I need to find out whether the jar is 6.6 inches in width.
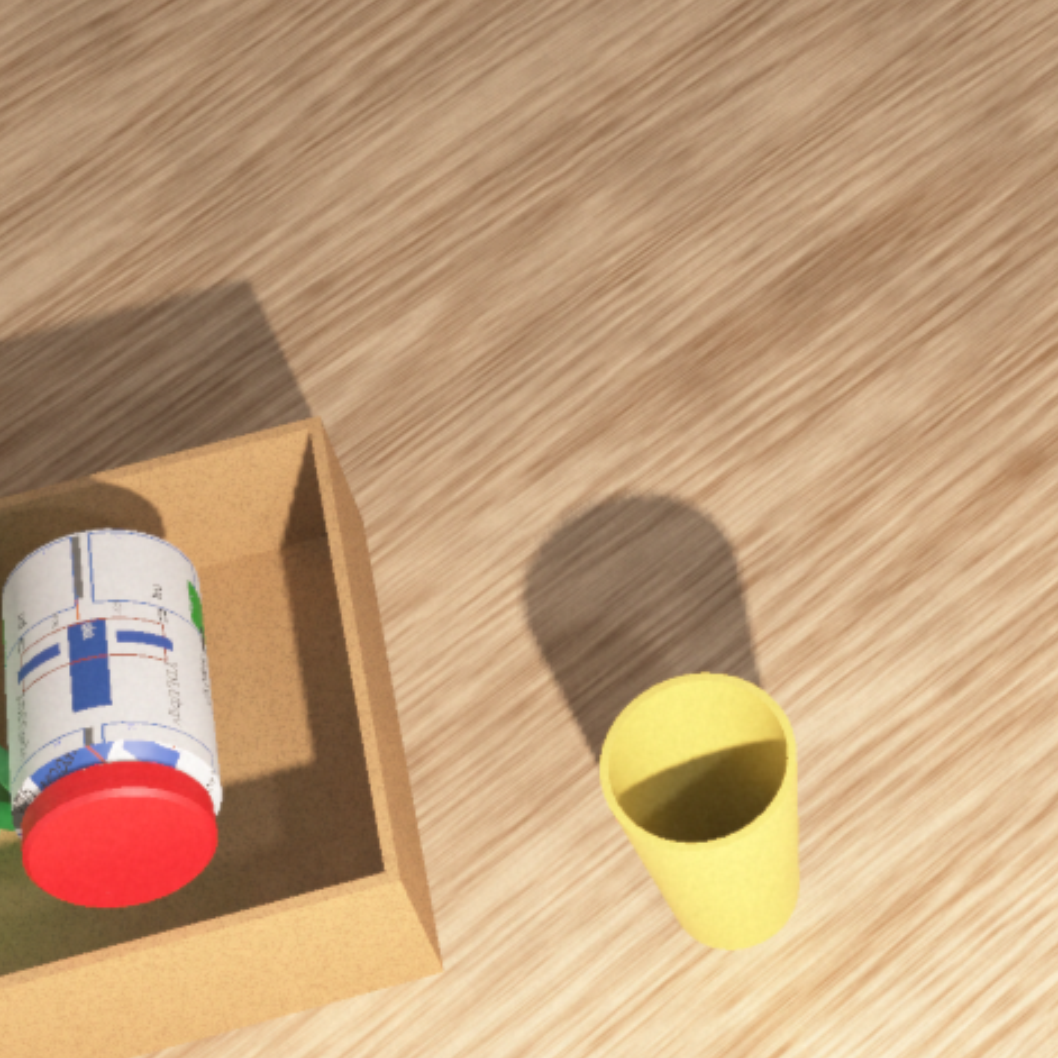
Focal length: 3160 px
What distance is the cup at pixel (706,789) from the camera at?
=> I'd say 44.7 inches.
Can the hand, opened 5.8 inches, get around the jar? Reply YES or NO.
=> YES
